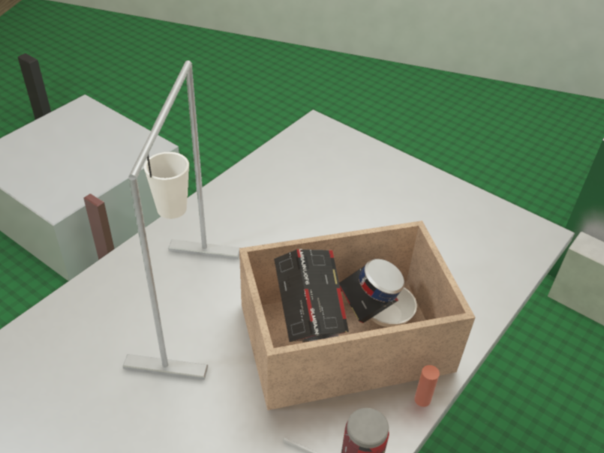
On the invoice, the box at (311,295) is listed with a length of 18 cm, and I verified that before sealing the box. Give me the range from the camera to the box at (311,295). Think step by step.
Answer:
Actual size = 18.0 cm (from the question)
Endpoints: (301, 249), (319, 338)
Size in pixels = √((319 - 301)² + (338 - 249)²) = 91 px
Focal length ≈ 680 px
Distance from the camera = focal length · actual size / size in pixels = 680 · 18.0 / 91 = 134.5 cm
